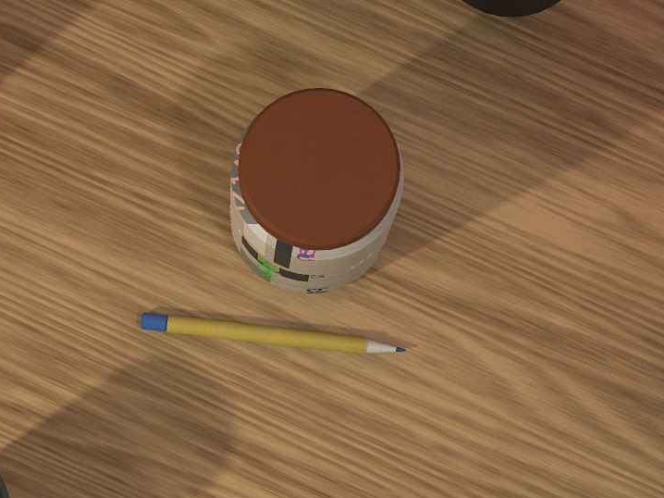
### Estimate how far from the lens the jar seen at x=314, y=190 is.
About 100.1cm.

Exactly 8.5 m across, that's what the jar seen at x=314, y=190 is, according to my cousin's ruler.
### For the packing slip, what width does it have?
That 8.5 m doesn't fit this picture. I'd estimate 8.5cm.

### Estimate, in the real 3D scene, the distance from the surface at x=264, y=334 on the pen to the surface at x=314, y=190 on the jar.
About 11.8cm.

